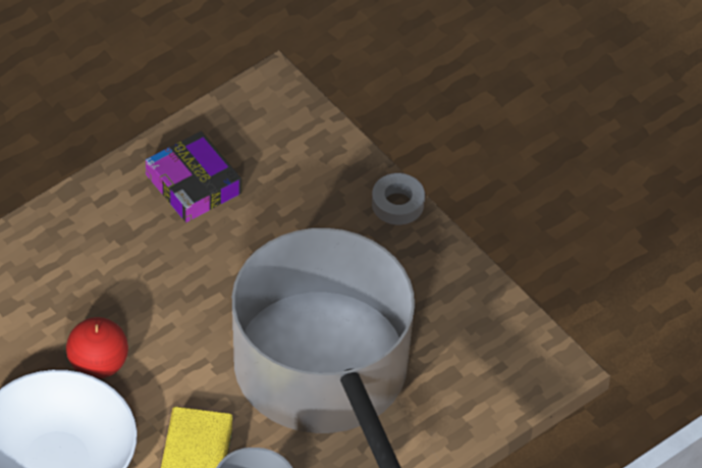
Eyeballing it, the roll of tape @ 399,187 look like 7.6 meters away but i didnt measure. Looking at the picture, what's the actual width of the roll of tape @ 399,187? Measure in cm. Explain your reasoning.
Depth ≈ 493.0 cm
Edge pixels: (372, 198), (423, 198)
Apparent size = 423 − 372 = 51 px
Focal length ≈ 4310 px
Physical size = depth × apparent size / focal length = 493.0 × 51 / 4310 = 5.8 cm
